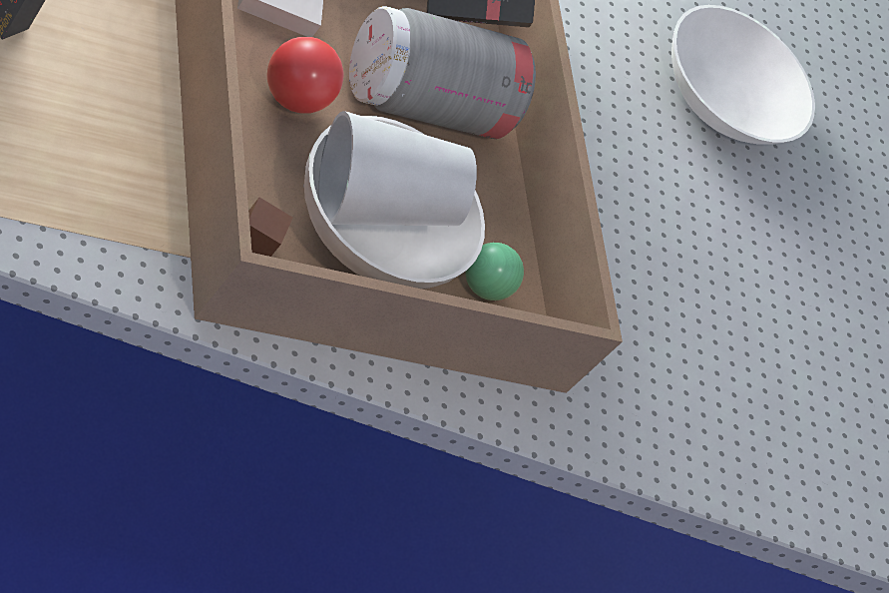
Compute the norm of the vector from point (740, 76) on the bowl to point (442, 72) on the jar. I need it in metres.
0.39 m.

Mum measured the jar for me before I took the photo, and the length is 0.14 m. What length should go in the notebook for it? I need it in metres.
0.14 m.

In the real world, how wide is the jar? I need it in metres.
0.08 m.

